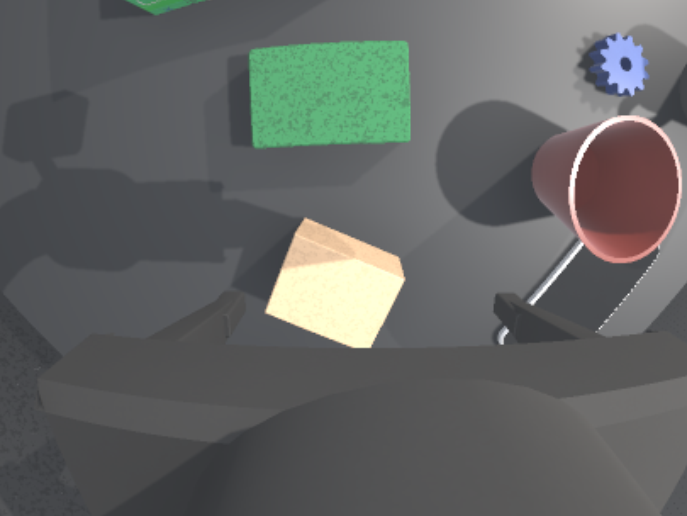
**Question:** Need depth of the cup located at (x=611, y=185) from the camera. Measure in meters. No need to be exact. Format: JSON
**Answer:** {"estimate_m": 0.24}

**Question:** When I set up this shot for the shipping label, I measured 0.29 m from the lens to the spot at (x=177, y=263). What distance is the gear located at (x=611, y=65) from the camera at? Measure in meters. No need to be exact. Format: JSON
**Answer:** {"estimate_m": 0.21}

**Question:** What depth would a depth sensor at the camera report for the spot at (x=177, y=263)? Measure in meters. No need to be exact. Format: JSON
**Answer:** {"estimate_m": 0.29}

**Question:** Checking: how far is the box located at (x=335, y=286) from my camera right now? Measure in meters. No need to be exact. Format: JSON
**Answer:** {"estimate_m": 0.24}

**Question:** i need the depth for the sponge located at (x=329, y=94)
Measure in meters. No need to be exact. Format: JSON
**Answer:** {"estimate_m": 0.22}

